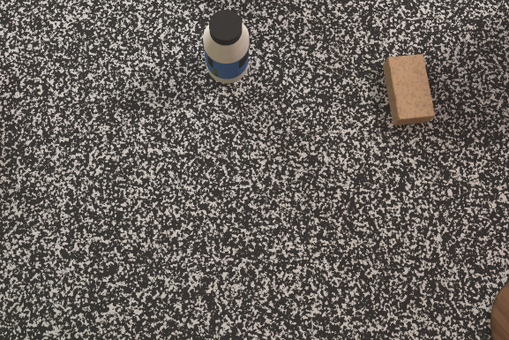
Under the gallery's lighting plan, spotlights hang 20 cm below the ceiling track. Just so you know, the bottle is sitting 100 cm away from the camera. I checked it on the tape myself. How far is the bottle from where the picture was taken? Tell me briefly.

100 cm, going by the figure you gave.

